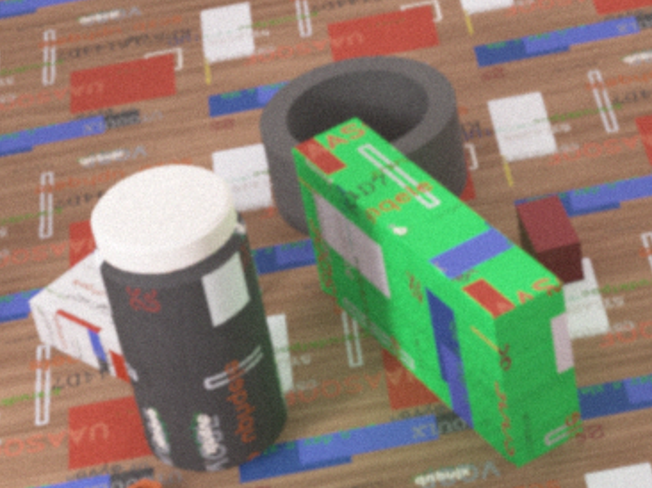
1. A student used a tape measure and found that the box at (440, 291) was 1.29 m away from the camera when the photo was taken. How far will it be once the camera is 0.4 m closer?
0.89 m.
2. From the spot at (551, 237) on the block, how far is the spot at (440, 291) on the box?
0.152 m.
